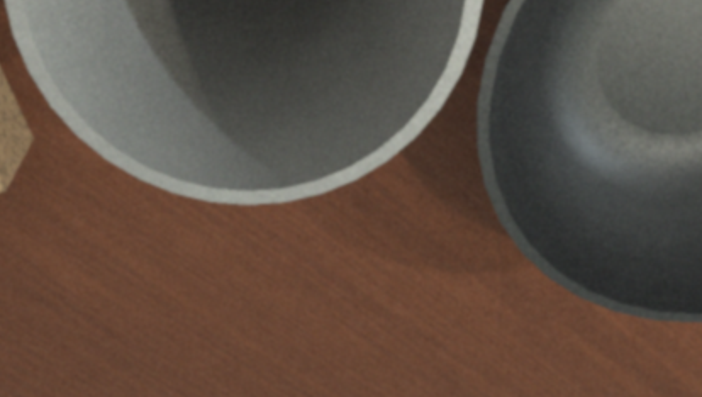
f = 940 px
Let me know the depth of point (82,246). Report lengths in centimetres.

29.2 centimetres

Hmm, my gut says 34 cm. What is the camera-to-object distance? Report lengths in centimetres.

29.2 centimetres

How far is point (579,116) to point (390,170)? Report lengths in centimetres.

5.7 centimetres

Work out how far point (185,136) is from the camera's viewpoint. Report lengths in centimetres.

19 centimetres

